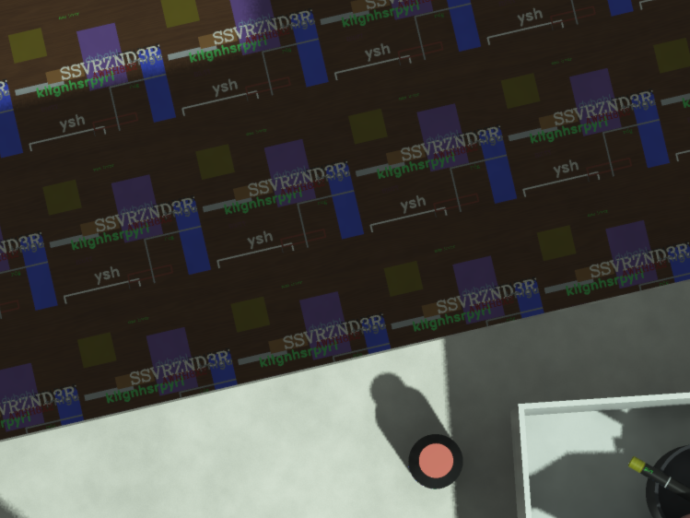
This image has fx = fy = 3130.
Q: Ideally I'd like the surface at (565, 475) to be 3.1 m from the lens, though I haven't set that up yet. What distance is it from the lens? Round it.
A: About 2.9 m
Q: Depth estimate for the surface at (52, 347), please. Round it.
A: About 3.6 m
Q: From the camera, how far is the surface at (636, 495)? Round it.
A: About 2.9 m
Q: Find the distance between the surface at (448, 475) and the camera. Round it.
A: About 2.8 m
